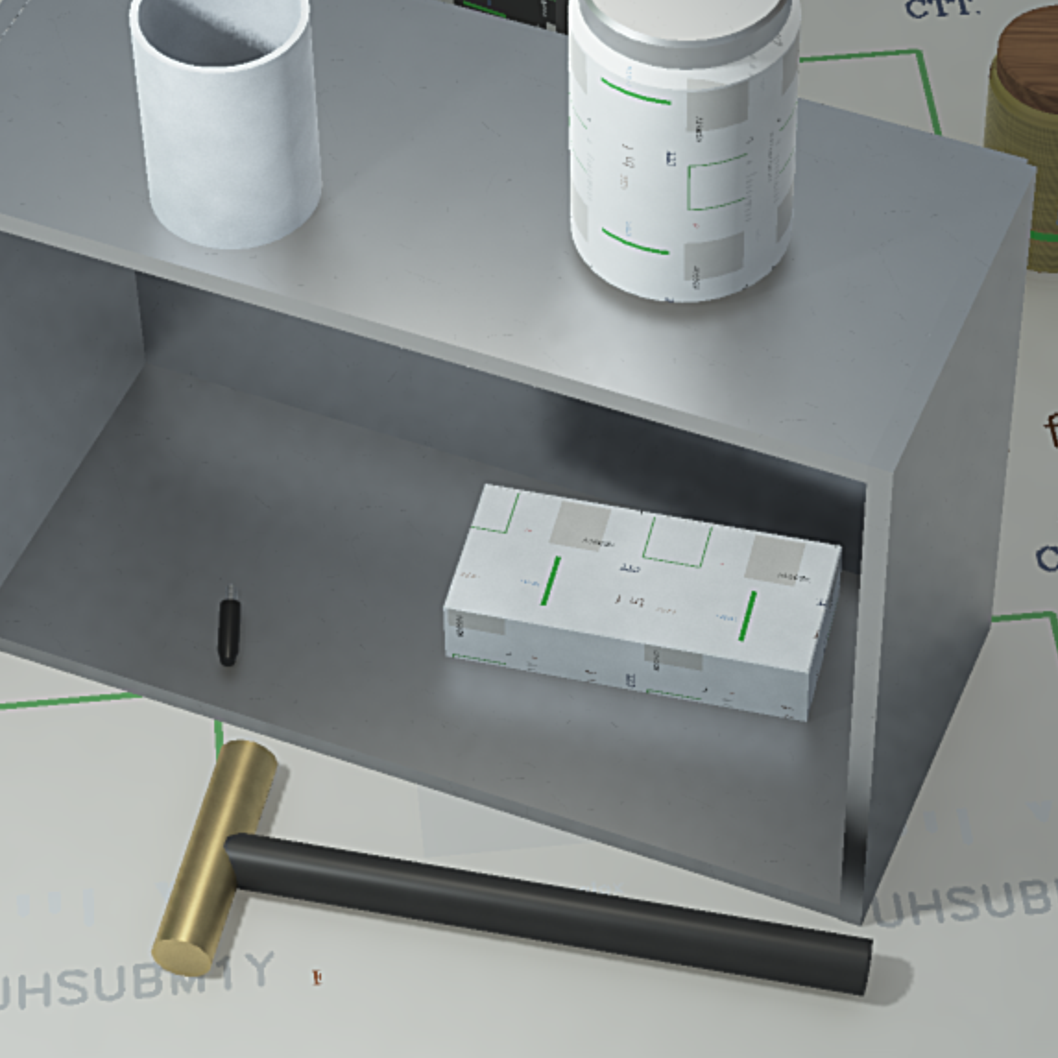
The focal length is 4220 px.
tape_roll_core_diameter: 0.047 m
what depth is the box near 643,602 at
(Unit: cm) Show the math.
Real size ≈ 8.3 cm
Edge pixels: (625, 686), (657, 514)
Size in pixels = √((657 − 625)² + (686 − 514)²) = 175 px
Distance = focal length × real size ÷ size in pixels = 4220 × 8.3 ÷ 175 = 200.1 cm
